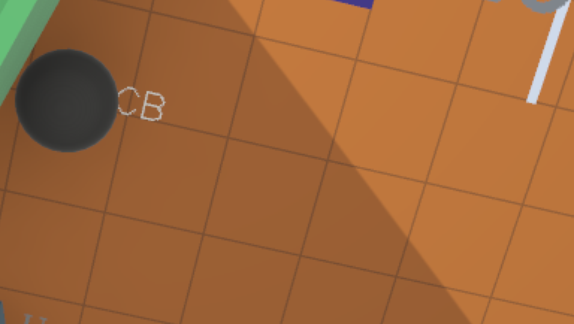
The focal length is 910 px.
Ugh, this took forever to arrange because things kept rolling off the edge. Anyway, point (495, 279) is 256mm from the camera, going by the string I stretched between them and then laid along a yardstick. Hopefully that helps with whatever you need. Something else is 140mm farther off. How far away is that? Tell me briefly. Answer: That comes to 396mm.
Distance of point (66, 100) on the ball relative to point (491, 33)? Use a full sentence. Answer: The segment joining point (66, 100) on the ball and point (491, 33) has a length of 109mm.
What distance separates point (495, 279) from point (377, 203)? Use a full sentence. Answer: The segment joining point (495, 279) and point (377, 203) has a length of 39mm.
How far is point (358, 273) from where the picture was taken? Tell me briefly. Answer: The distance between the lens and point (358, 273) is 250mm.
